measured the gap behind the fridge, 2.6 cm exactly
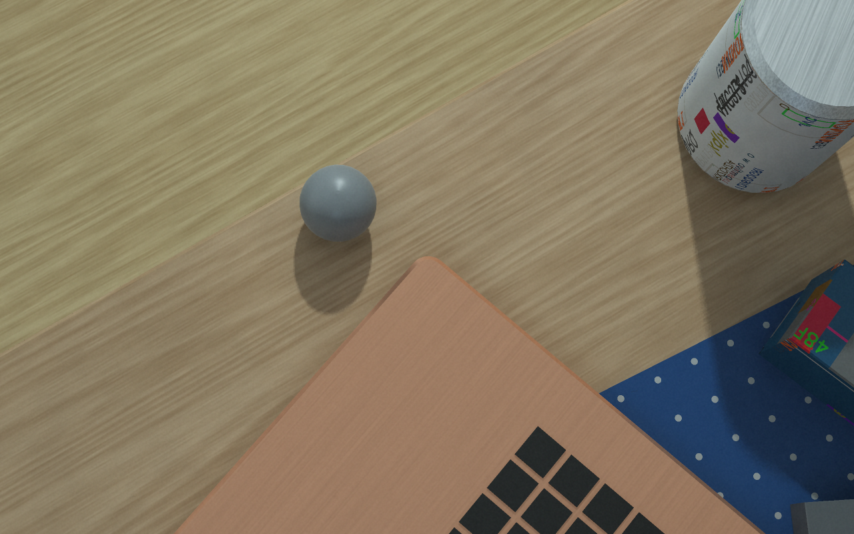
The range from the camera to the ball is 56 cm.
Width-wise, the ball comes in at 3.3 cm.
